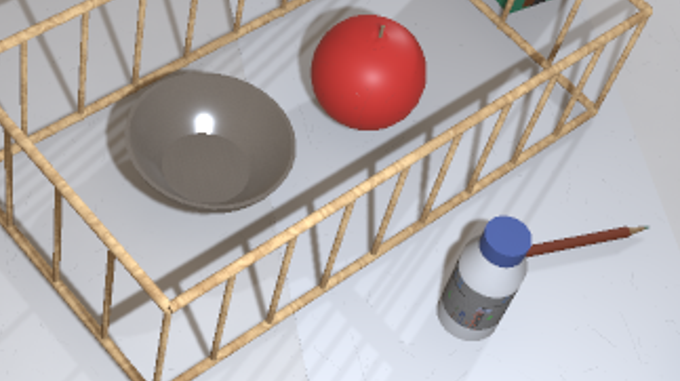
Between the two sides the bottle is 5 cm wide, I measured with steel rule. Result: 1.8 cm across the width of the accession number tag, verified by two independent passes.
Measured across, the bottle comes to 5 cm.
